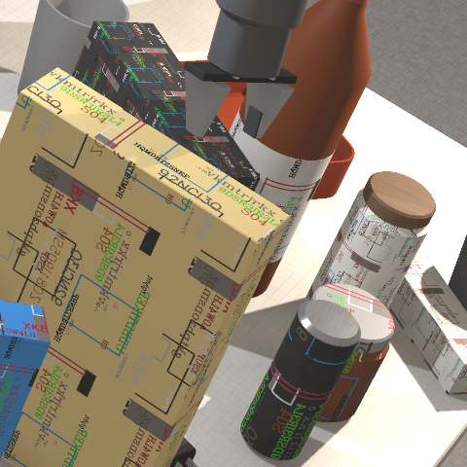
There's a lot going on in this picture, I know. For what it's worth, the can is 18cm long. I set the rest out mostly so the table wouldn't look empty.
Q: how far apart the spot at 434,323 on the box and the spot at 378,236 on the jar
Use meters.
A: Roughly 0.16 m
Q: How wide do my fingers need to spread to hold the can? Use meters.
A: Roughly 0.07 m
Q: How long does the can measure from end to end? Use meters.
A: 0.18 m
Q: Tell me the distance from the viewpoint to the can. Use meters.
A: Roughly 2.48 m
